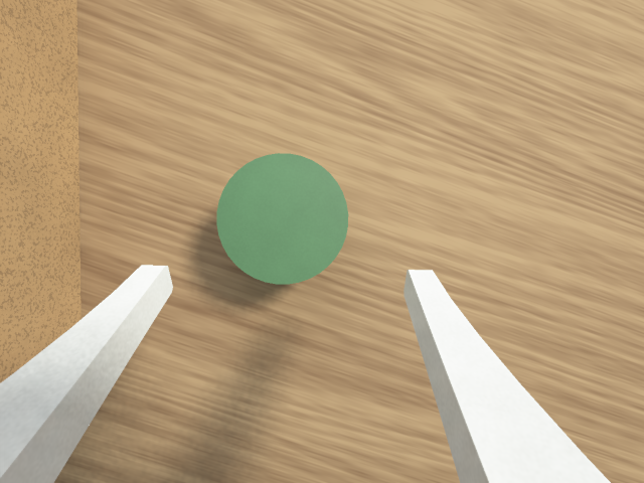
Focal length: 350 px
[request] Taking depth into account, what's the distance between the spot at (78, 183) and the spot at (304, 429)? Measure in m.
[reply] 0.168m.
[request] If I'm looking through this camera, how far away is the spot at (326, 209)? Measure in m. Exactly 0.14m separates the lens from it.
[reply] 0.14m.
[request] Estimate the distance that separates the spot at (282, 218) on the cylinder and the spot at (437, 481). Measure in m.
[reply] 0.161m.
